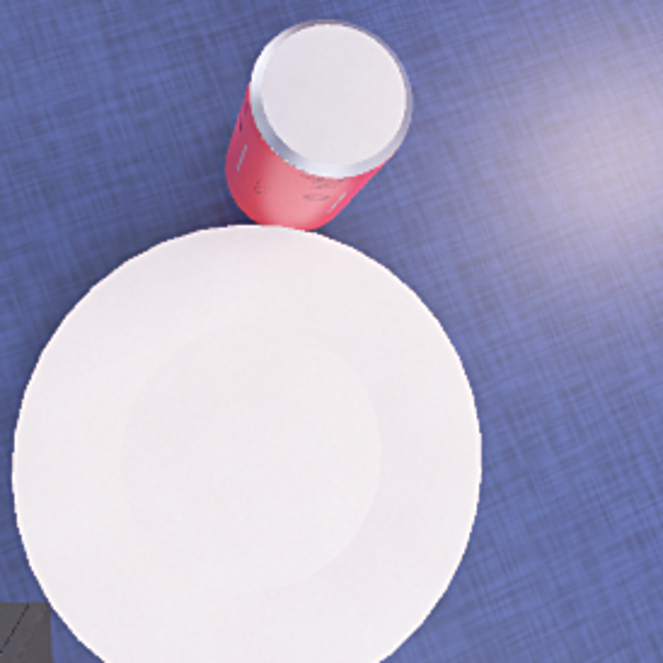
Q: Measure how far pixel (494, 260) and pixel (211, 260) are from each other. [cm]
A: 15
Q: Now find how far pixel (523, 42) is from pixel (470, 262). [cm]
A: 13
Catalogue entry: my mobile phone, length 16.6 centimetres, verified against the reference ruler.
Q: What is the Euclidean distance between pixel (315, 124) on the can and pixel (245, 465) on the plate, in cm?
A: 17.9
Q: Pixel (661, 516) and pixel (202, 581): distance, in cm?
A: 23.7
